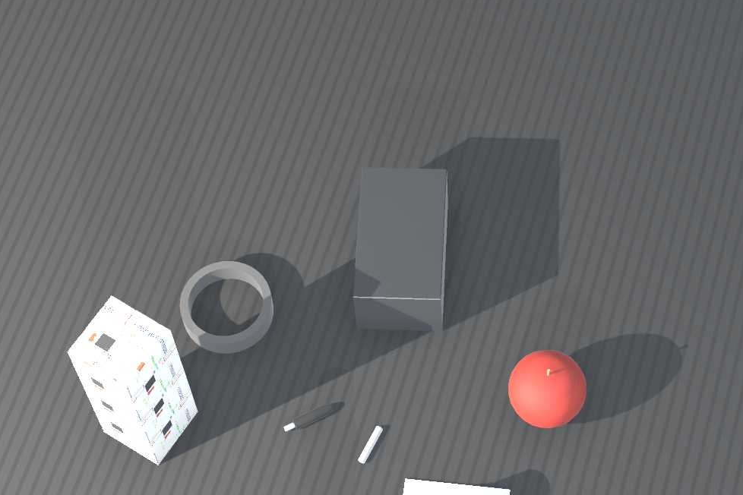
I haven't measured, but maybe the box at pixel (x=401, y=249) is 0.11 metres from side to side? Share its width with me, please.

The span of the box at pixel (x=401, y=249) from edge to edge is 0.09 metres.

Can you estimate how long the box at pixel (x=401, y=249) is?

The true length of the box at pixel (x=401, y=249), not its pixel size, is 0.16 metres.

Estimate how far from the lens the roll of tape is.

The depth of the roll of tape is 1.98 metres.

